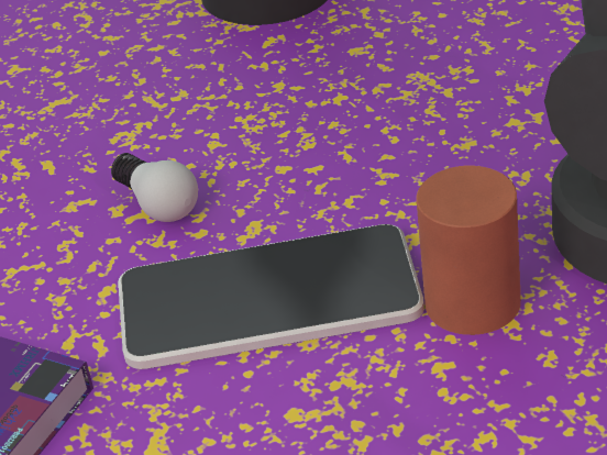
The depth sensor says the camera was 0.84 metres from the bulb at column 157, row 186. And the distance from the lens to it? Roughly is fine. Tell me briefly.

0.84 metres from the camera.

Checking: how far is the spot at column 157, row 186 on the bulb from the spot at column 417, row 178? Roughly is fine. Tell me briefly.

It comes to 0.14 metres.

